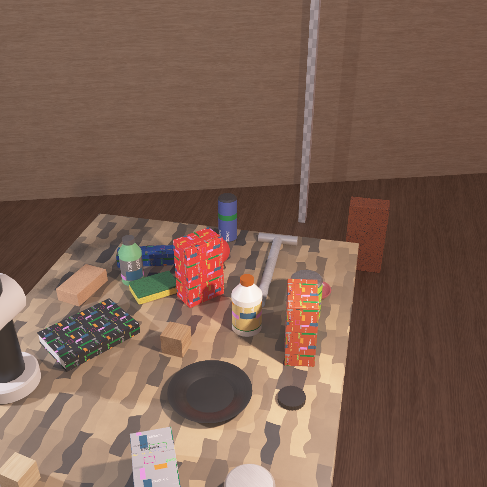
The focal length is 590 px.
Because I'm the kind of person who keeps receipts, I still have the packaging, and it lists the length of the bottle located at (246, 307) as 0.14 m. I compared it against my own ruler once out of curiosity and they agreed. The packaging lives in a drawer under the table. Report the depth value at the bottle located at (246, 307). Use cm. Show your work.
True size ≈ 14.0 cm (from the question)
Edges: (247, 273), (247, 336)
Size in pixels = 336 − 273 = 63 px
Distance from the camera = focal length × true size ÷ size in pixels = 590 × 14.0 ÷ 63 = 131.1 cm
